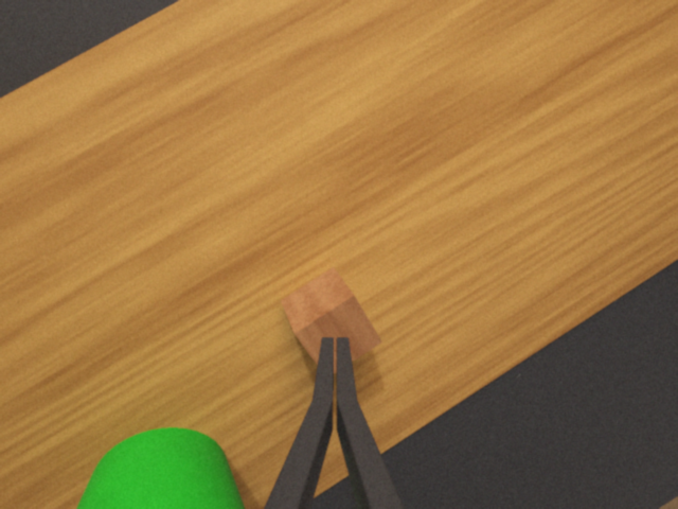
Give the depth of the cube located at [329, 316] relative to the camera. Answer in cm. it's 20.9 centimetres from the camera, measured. 20.9
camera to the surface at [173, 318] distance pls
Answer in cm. 22.1
